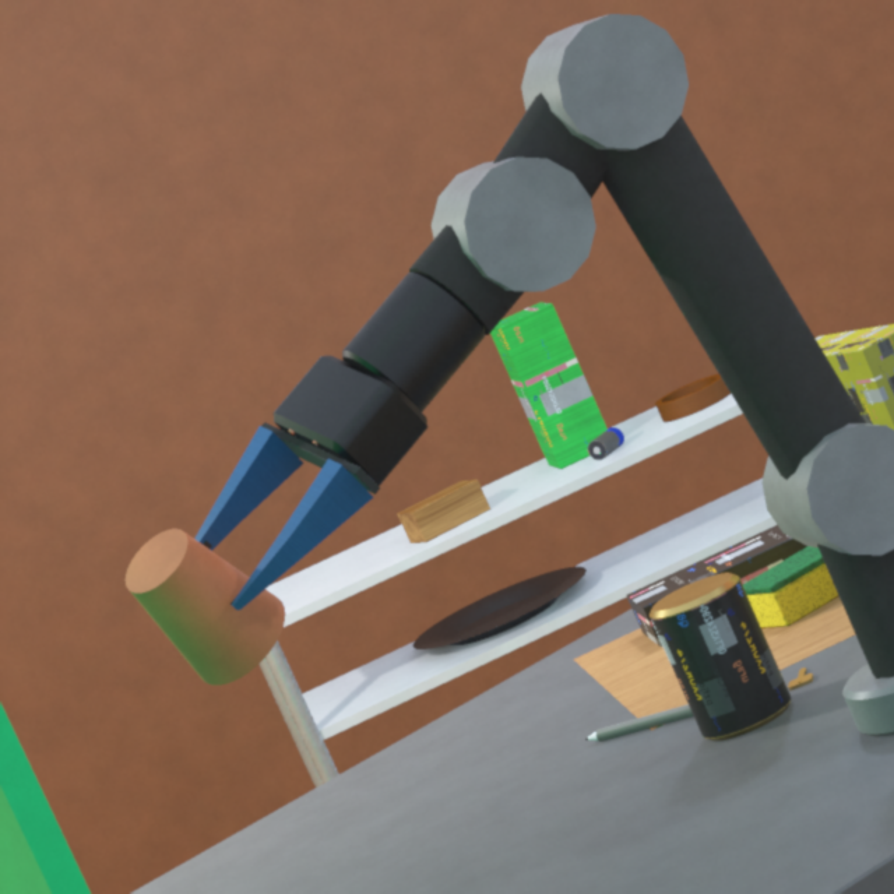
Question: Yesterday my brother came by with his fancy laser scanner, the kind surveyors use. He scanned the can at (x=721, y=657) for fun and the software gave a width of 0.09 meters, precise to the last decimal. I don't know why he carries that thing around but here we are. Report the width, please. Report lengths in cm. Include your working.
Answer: Physical span = 9.0 cm (from the question)
There's nothing to calculate: the width is 9.0 cm.
